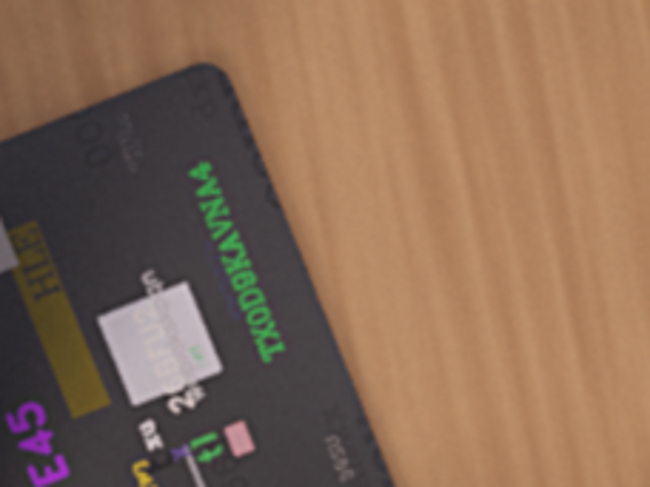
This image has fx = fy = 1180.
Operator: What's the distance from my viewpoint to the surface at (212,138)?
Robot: 0.129 m.
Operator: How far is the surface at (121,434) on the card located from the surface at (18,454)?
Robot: 0.011 m.
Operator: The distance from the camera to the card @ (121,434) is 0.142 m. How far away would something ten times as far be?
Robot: 1.42 m.
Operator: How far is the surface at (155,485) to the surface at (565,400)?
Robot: 0.05 m.
